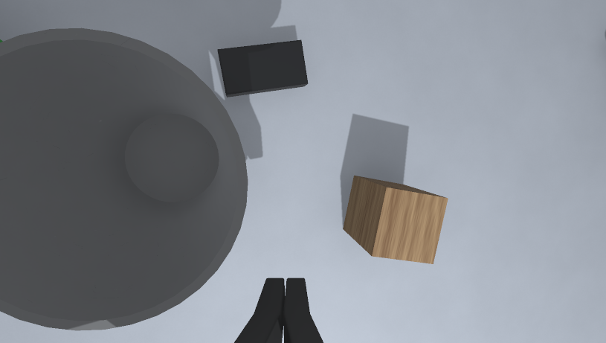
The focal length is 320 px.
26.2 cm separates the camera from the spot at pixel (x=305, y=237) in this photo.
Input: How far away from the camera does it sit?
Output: 26.2 cm.
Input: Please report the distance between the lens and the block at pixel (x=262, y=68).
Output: 22.4 cm.
